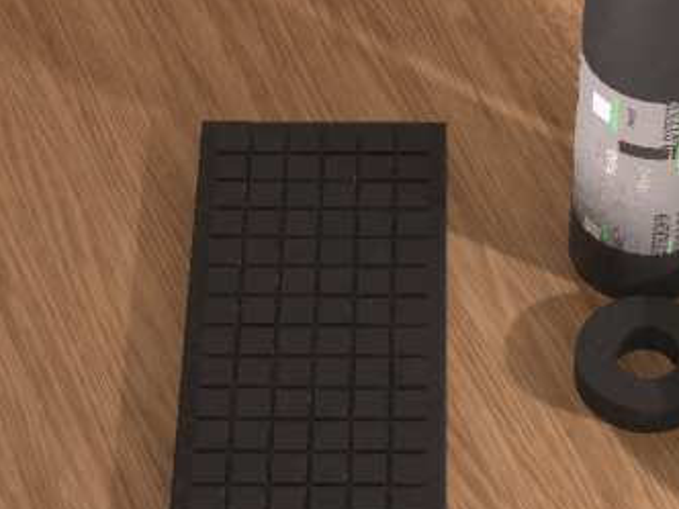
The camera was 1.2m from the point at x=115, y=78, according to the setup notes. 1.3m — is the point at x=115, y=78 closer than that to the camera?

Yes

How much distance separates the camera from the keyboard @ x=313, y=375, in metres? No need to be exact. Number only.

1.1

